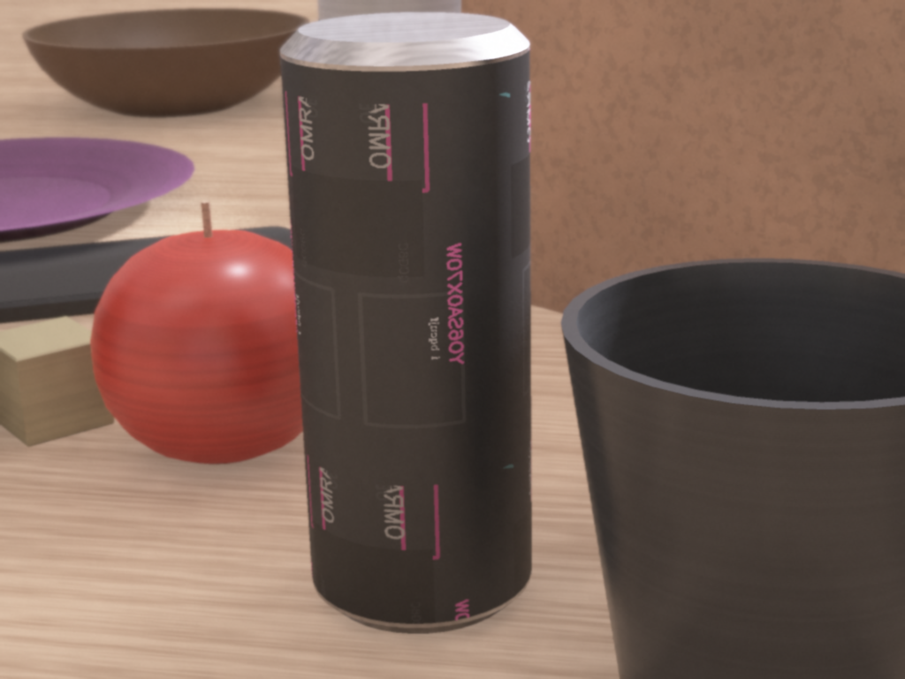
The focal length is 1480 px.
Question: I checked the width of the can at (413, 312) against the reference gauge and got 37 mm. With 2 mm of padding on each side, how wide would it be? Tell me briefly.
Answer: Going by the figure you gave, it's 41 mm.

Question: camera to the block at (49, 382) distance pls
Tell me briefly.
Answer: The depth is 317 mm.

